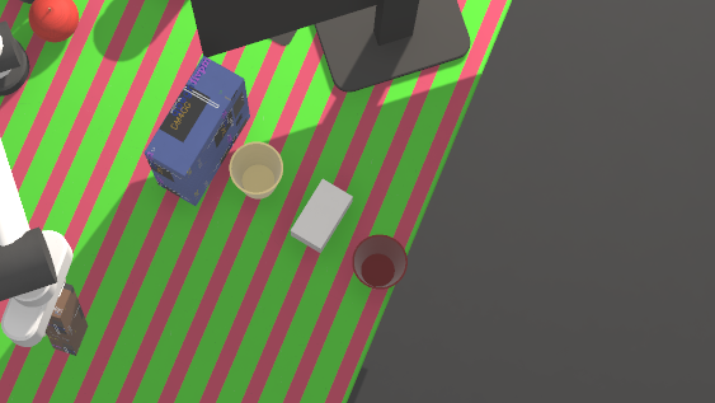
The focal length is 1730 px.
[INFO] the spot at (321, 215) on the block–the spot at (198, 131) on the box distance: 0.26 m
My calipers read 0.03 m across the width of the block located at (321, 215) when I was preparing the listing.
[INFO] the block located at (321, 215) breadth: 0.03 m
